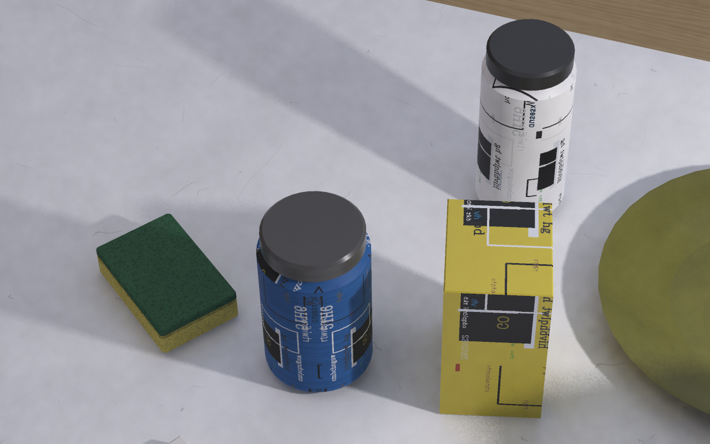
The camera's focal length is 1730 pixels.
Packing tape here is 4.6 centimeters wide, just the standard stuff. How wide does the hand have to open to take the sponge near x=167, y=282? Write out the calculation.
Distance ~ 118.0 cm
Edge pixels: (130, 310), (203, 253)
Size in pixels = sqrt((203 - 130)**2 + (310 - 253)**2) = 93 px
Physical size = distance * size in pixels / focal length = 118.0 * 93 / 1730 = 6.3 cm
